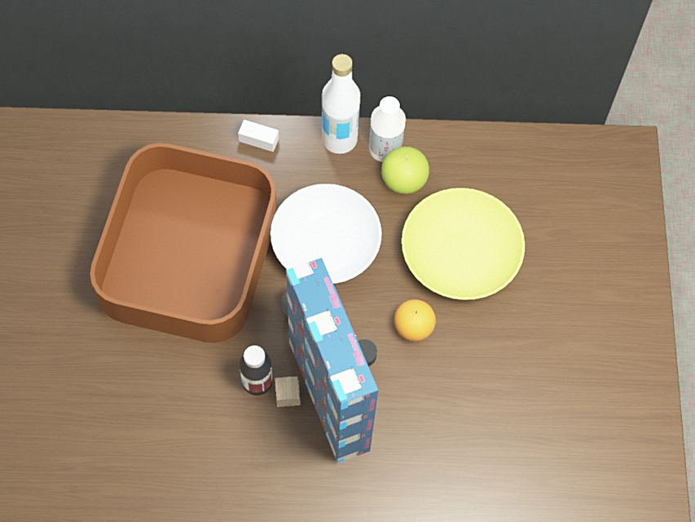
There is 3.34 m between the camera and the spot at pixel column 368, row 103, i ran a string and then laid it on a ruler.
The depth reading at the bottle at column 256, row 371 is 2.44 m.
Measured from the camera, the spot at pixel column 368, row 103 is 3.34 m away.
